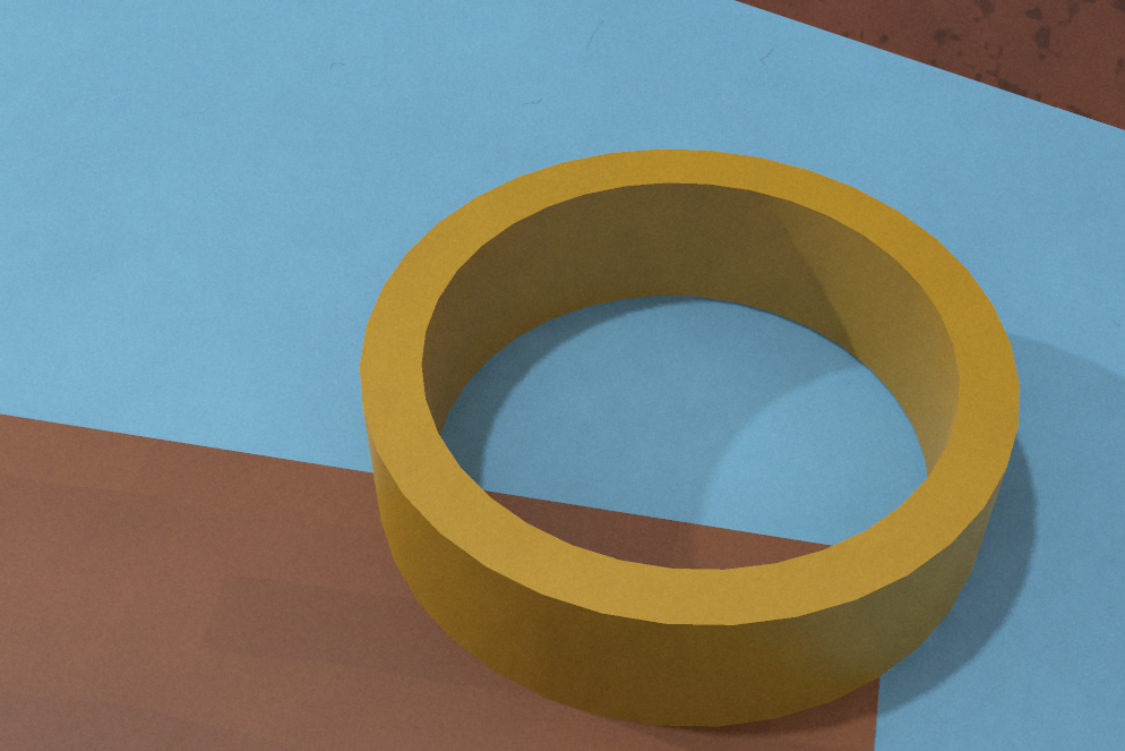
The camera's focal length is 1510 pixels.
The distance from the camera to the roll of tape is 24.8 cm.
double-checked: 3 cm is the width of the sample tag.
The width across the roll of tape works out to 8.8 cm.
